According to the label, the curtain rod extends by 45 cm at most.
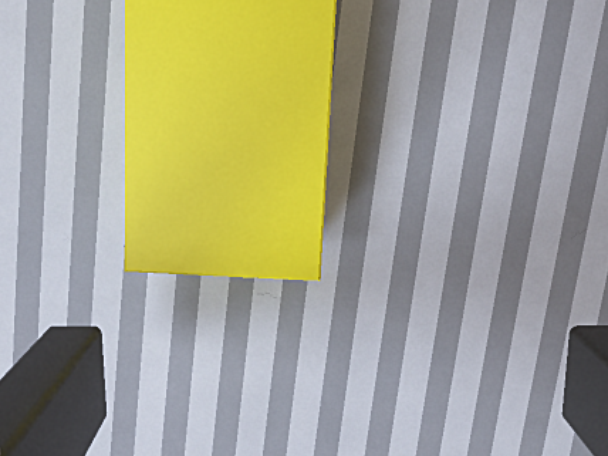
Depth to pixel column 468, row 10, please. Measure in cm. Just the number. 19
